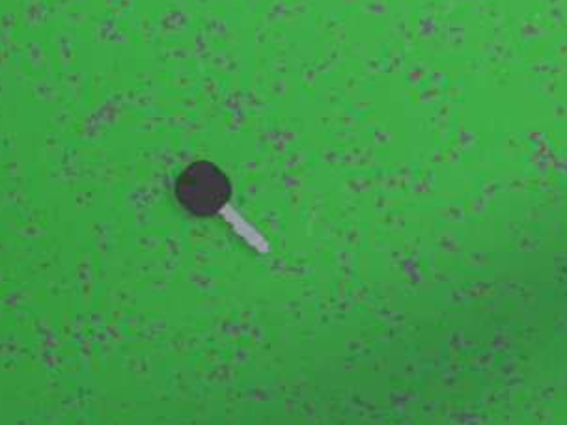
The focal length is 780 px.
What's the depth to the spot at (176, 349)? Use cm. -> ~41.2 cm
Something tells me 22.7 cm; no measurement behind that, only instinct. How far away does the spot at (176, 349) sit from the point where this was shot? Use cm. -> ~41.2 cm
